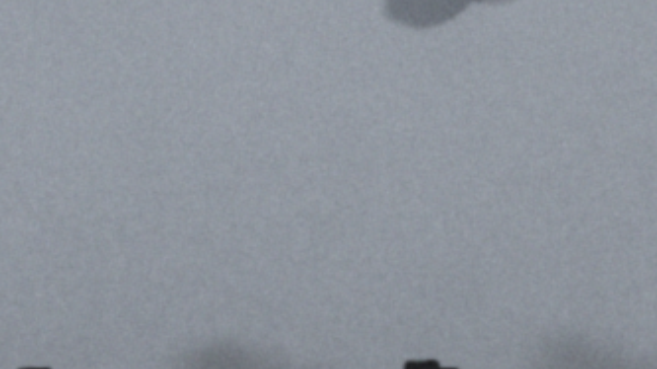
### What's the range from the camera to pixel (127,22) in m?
0.217

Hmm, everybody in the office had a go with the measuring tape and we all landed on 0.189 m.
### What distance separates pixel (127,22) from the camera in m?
0.189

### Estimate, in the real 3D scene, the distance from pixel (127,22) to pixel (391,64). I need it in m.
0.05

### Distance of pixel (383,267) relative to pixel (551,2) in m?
0.059

